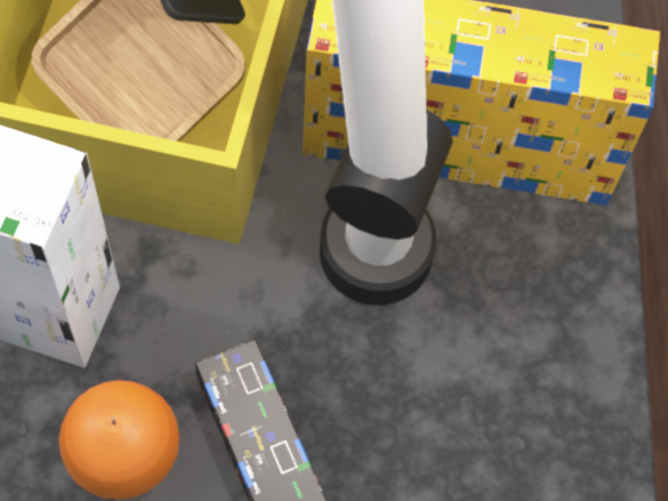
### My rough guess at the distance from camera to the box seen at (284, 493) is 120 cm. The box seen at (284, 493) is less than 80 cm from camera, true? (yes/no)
no

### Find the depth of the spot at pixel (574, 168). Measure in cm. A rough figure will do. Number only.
105

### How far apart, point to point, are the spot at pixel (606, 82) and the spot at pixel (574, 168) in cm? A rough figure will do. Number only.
10

